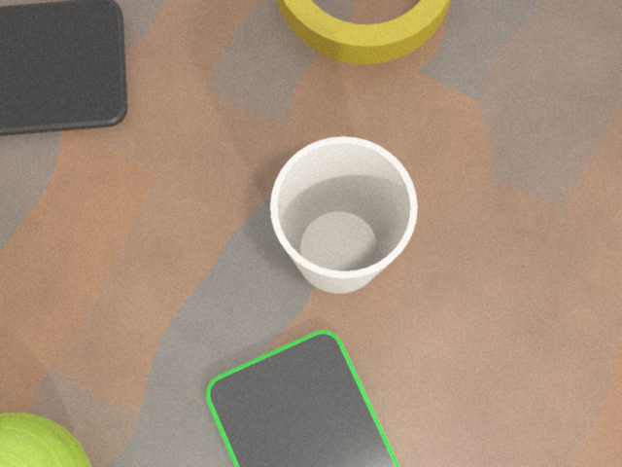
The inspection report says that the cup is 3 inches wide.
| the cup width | 3 inches. |
